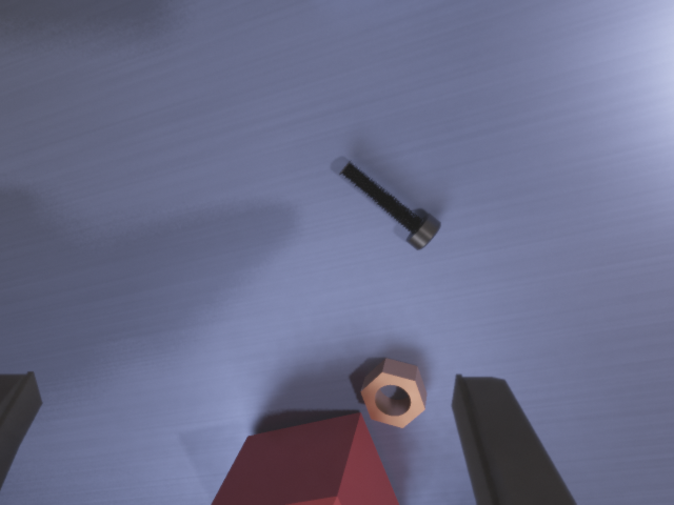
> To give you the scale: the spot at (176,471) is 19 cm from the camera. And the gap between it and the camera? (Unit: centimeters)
19 centimetres
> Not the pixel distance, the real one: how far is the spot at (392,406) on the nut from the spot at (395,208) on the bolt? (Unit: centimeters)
About 5.3 centimetres
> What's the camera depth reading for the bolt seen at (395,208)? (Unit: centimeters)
About 14.3 centimetres
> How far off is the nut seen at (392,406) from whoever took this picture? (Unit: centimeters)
About 16.3 centimetres
